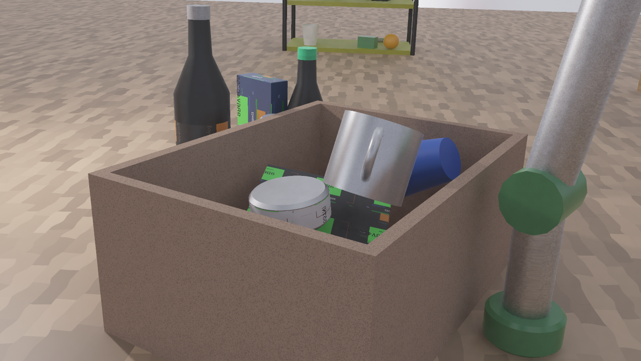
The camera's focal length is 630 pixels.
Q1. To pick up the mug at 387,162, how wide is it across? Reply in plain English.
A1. 8.5 cm or so.

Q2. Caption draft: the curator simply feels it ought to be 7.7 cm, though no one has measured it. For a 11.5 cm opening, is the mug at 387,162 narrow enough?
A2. yes

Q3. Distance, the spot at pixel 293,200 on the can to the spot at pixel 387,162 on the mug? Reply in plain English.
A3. It comes to 10.2 cm.

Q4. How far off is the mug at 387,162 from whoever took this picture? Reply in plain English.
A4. The depth is 63.7 cm.

